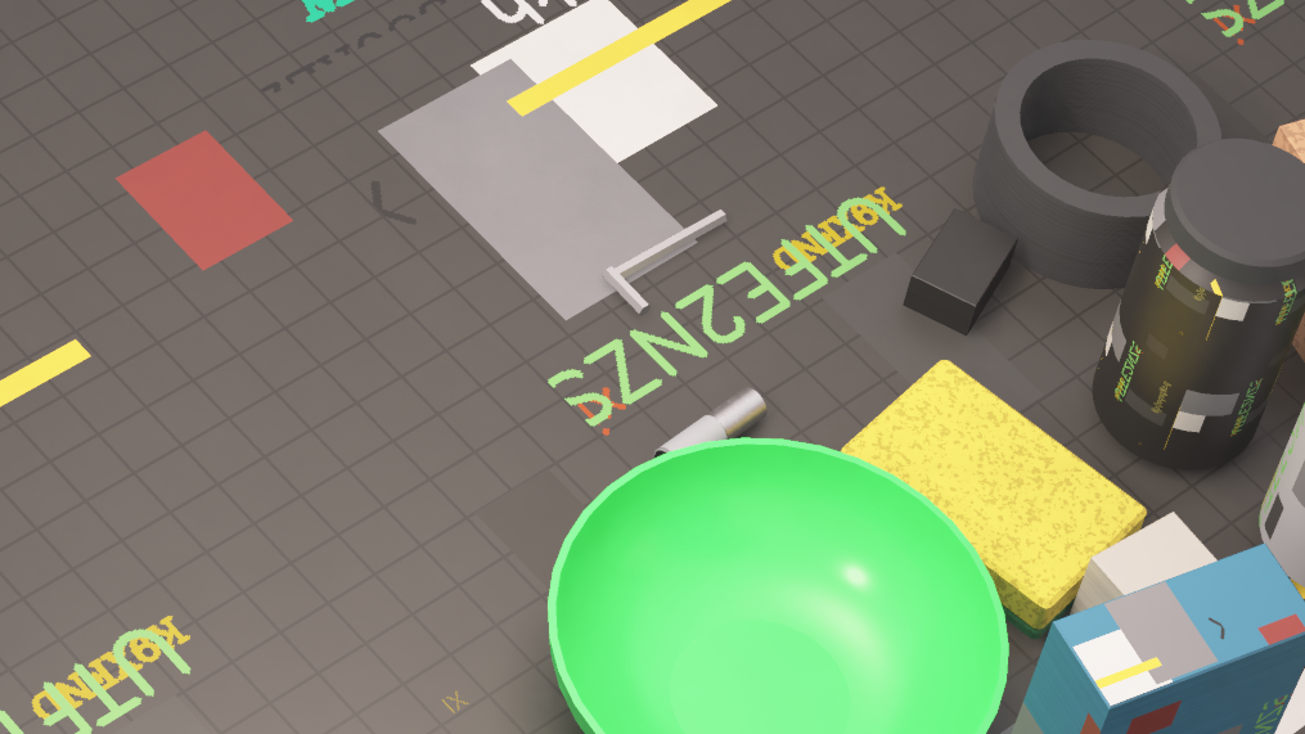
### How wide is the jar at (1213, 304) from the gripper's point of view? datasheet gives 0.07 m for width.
0.07 m

